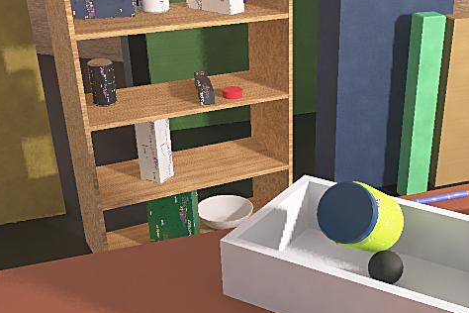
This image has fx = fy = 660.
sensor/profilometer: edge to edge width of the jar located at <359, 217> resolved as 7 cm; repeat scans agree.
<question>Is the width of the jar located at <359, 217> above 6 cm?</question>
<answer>yes</answer>
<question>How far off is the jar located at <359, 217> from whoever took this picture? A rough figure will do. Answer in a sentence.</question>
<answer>The camera is 72 cm from the jar located at <359, 217>.</answer>
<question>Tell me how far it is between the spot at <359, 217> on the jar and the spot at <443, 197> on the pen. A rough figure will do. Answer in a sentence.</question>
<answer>It comes to 33 cm.</answer>
